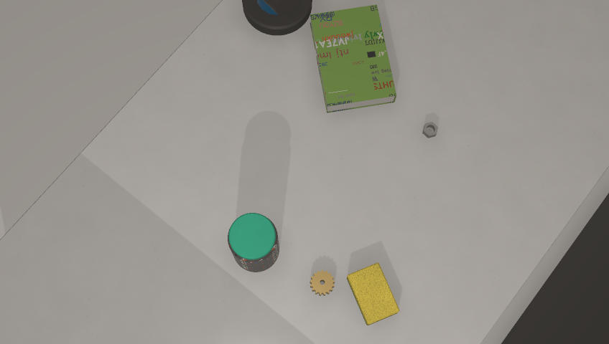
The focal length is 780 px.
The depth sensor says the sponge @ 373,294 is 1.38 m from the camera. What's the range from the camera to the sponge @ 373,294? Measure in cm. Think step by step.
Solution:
Depth ~ 138.0 cm (your figure)
No estimate is needed, so the answer is 138.0 cm.
